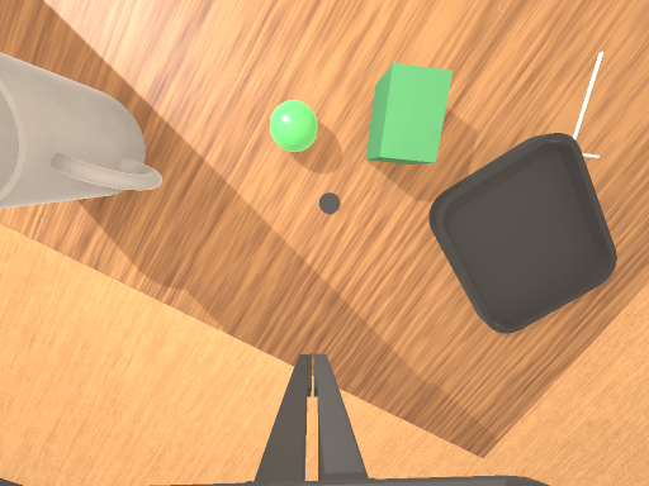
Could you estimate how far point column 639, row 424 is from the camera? approximately 159.8 cm
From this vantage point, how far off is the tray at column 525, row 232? approximately 25.8 cm
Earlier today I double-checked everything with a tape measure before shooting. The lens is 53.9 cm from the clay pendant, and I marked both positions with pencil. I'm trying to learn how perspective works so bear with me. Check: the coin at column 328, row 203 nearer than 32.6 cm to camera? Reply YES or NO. YES
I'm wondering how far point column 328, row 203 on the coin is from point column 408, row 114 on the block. approximately 9.3 cm
